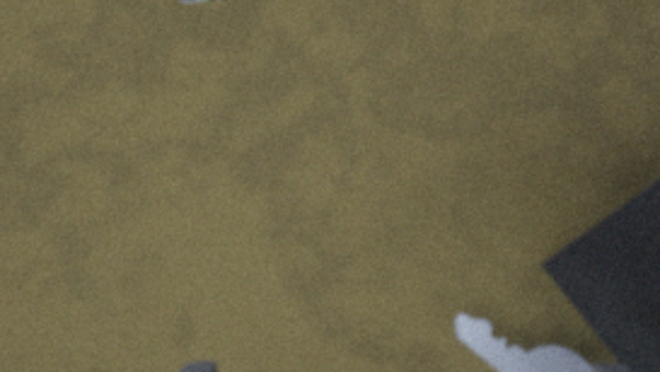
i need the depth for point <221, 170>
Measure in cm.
17.6 cm.
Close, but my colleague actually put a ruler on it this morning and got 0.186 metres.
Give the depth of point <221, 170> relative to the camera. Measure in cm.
18.6 cm.
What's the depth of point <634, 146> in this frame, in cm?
18.7 cm.
